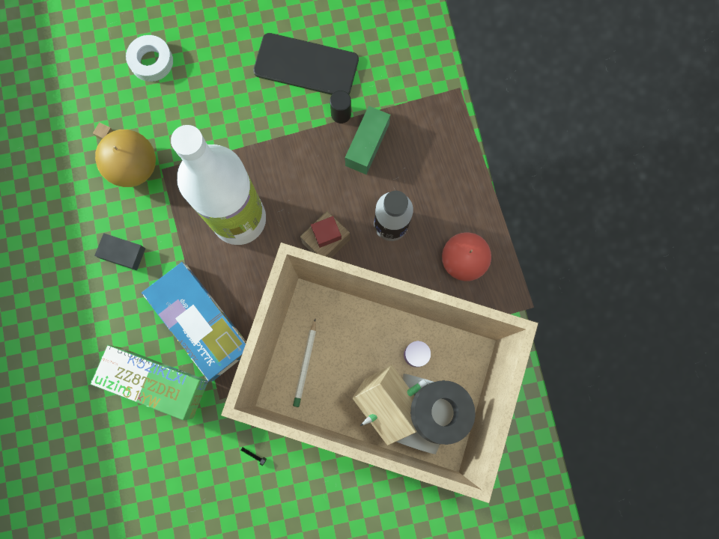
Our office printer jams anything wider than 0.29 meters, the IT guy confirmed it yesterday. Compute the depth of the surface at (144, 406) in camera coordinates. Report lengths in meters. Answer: Maybe 0.911 meters.
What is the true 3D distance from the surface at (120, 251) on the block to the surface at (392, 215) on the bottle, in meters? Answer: About 0.372 meters, straight-line.
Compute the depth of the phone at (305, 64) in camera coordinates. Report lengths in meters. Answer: Depth: 0.989 meters.
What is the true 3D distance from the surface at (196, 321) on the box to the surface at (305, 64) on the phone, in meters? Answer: Approximately 0.396 meters.
